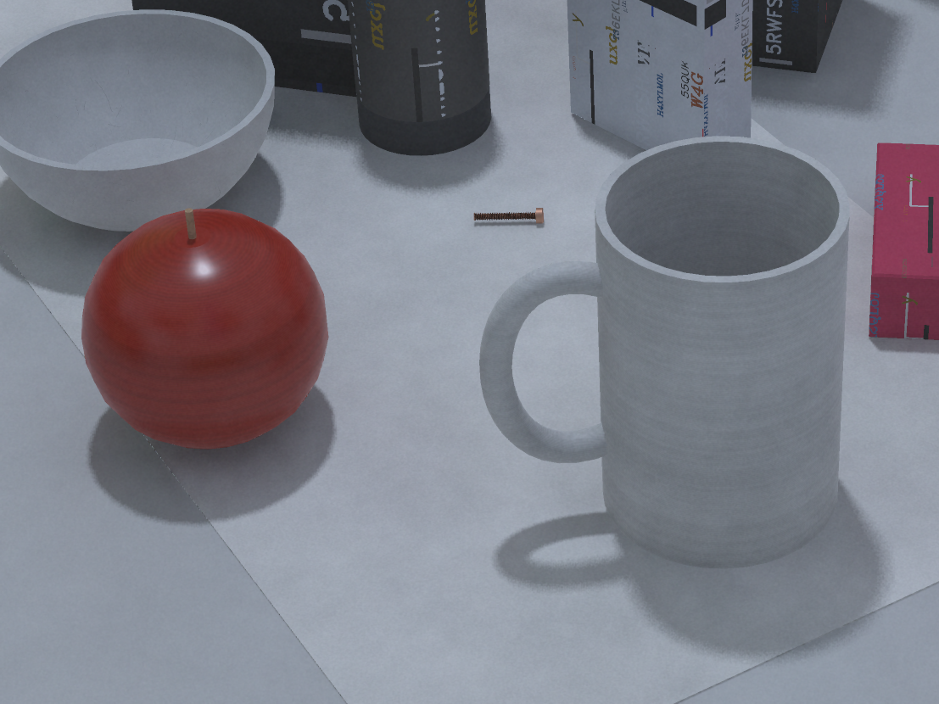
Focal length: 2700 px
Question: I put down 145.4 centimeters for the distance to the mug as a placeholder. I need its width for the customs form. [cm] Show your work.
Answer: Distance from the camera ≈ 79.5 cm
Edges: (481, 342), (843, 357)
Apparent size = √((843 - 481)² + (357 - 342)²) = 362 px
Actual size = distance from the camera × apparent size / focal length = 79.5 × 362 / 2700 = 10.7 cm
